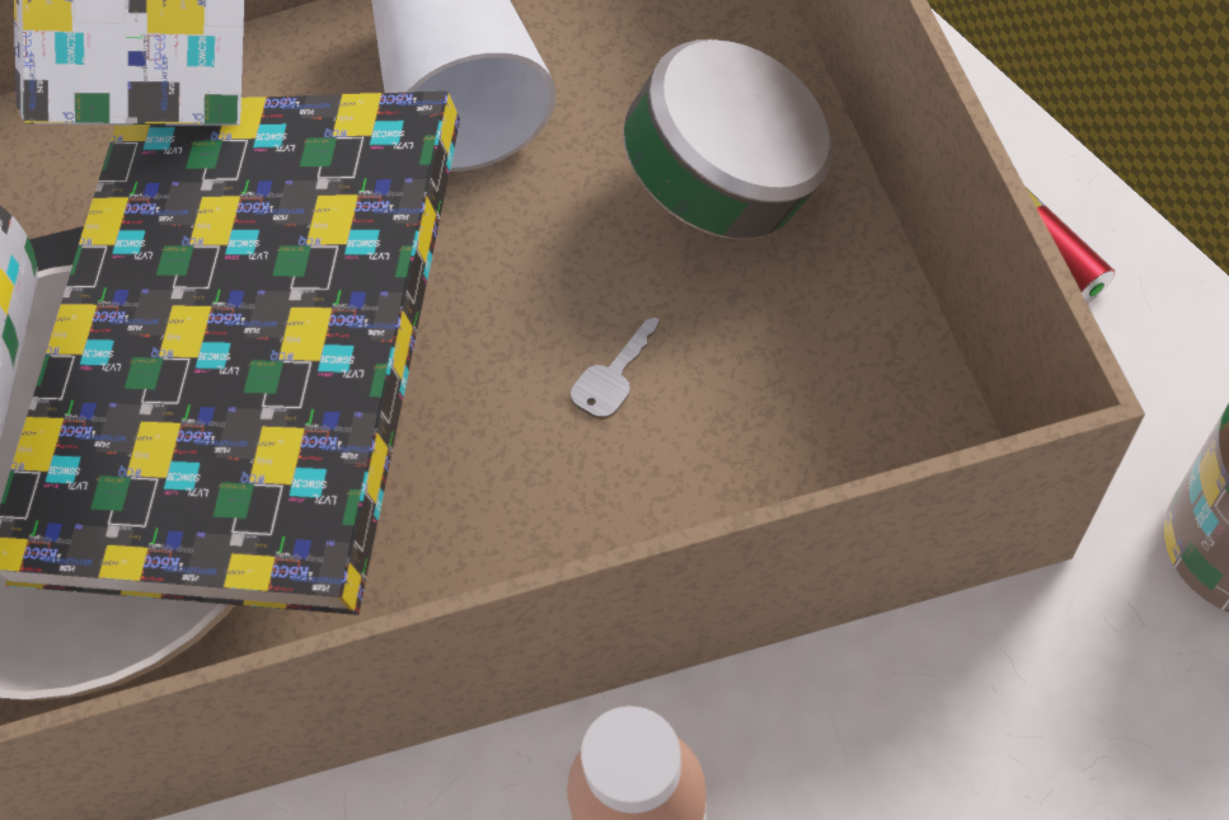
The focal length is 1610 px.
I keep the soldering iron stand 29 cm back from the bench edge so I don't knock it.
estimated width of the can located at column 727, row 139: 8 cm
